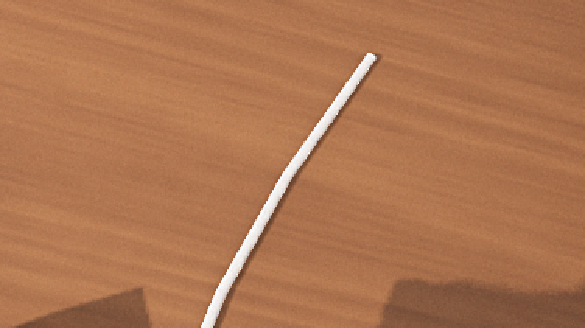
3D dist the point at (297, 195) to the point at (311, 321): 4.6 cm
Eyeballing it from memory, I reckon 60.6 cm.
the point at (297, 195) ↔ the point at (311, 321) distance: 4.6 cm
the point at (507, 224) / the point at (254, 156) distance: 10 cm
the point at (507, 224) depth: 19.5 cm
